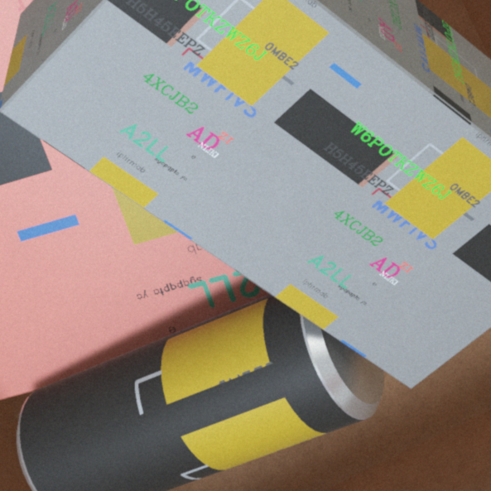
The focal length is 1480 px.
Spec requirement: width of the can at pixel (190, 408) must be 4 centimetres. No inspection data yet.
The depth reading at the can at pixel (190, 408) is 51.7 centimetres.
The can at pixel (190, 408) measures 5.2 centimetres across.
